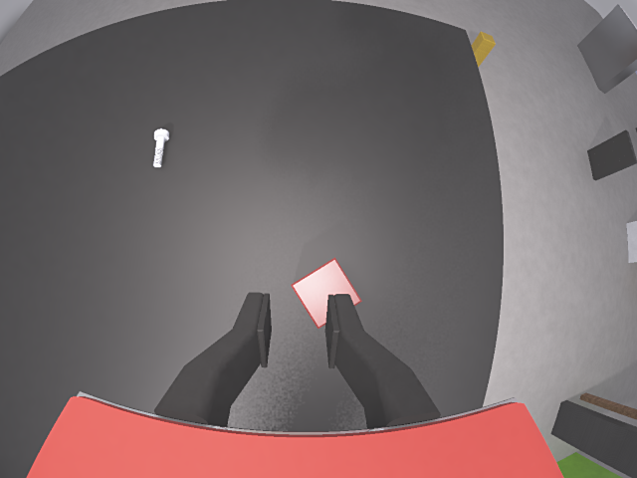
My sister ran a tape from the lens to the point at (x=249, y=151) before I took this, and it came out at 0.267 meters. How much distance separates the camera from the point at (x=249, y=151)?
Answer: 0.267 meters
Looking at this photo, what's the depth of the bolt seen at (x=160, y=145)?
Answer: around 0.252 meters
